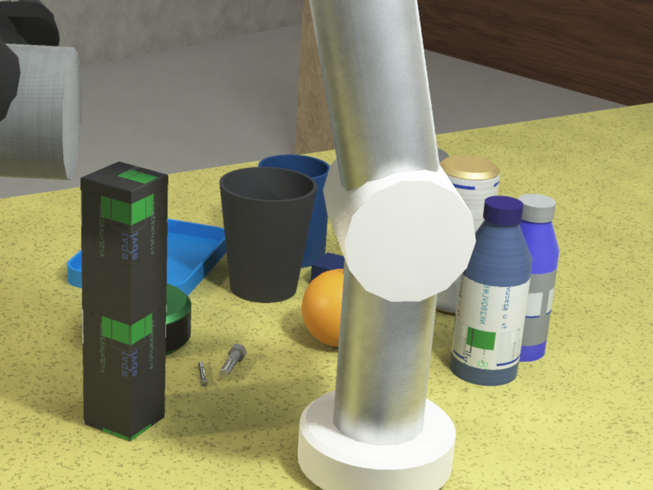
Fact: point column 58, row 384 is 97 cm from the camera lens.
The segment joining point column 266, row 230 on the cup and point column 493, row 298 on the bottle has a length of 21 cm.
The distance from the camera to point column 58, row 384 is 97 cm.
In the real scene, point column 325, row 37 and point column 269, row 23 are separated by 388 cm, point to point.
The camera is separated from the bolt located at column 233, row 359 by 100 cm.
